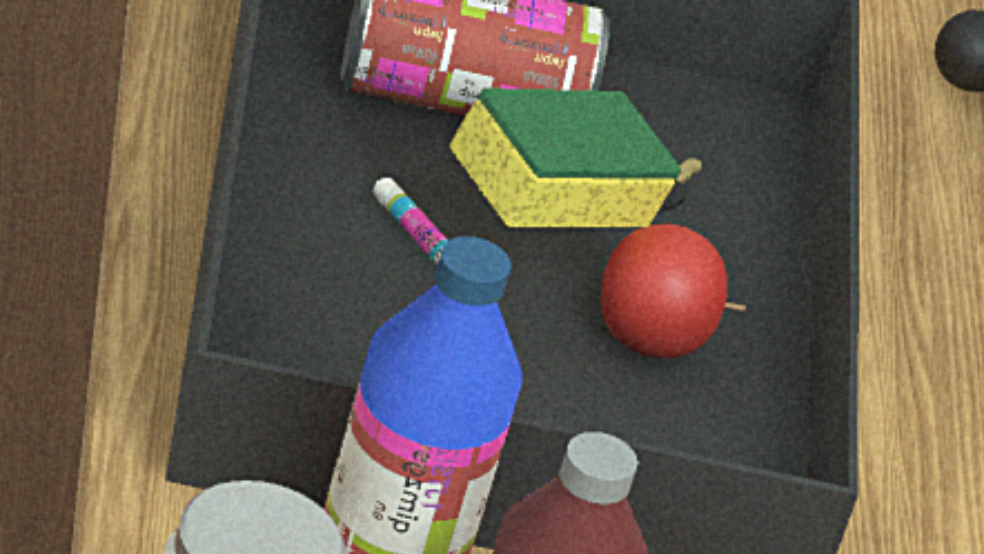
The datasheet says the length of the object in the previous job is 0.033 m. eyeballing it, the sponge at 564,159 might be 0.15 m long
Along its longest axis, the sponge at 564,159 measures 0.1 m.
